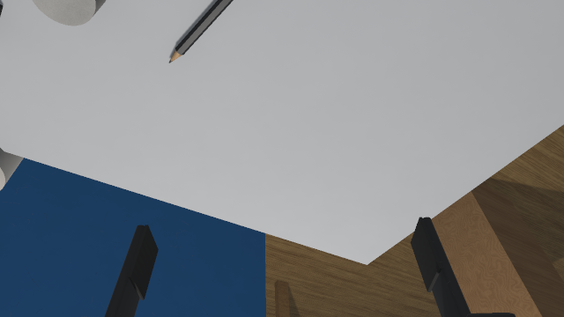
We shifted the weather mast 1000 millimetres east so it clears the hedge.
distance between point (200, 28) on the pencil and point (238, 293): 678 millimetres.
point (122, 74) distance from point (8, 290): 510 millimetres.
